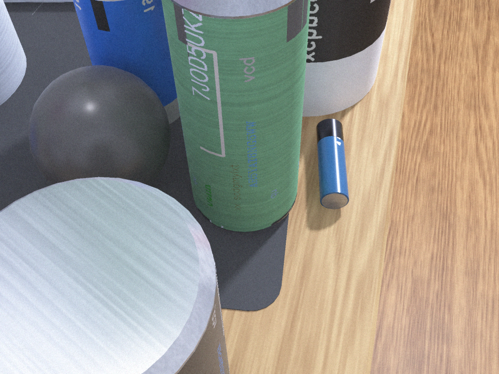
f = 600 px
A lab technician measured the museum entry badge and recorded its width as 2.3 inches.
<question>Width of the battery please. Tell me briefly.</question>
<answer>Looks like 0.5 inches.</answer>
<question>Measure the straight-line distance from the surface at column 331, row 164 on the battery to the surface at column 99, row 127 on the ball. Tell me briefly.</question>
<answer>Around 4.6 inches.</answer>
